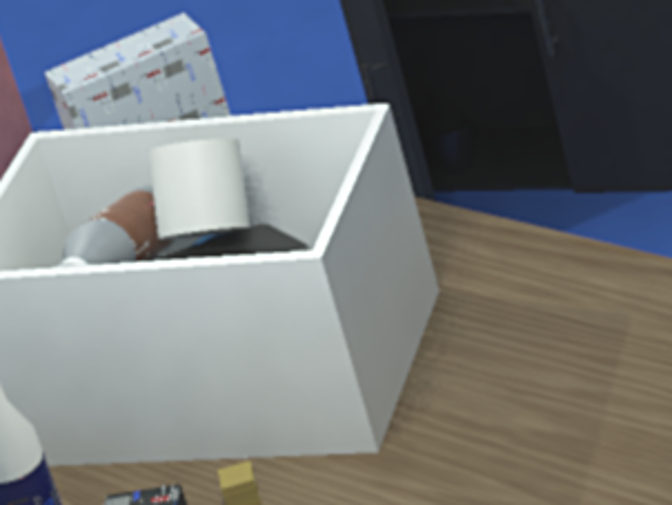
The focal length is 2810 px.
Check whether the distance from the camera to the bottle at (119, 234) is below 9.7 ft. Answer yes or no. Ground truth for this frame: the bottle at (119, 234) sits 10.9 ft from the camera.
No
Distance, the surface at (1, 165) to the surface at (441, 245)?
Roughly 3 ft
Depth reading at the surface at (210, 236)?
Roughly 11.3 ft
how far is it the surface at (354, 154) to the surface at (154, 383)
Roughly 1.2 ft
